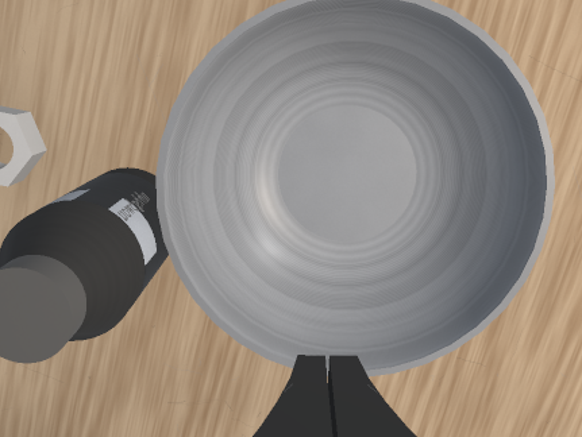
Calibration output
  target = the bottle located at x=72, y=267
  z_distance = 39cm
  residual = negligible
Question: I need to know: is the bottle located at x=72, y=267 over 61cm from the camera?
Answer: no

